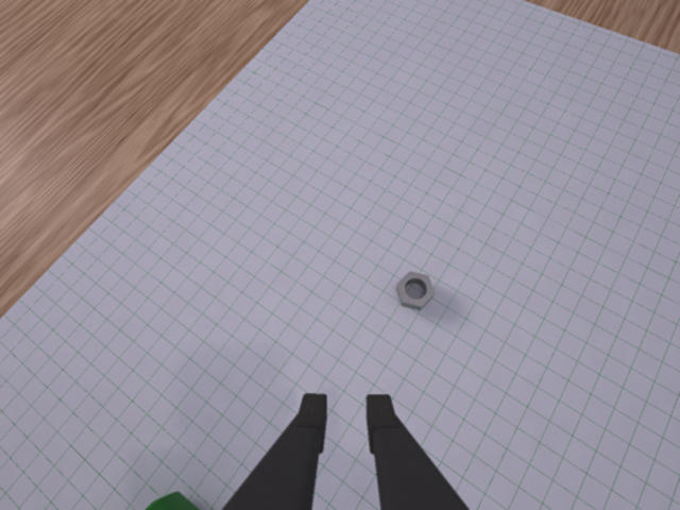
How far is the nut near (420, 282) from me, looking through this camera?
225 mm
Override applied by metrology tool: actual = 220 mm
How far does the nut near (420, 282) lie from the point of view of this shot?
220 mm
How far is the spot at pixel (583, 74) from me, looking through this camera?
273 mm
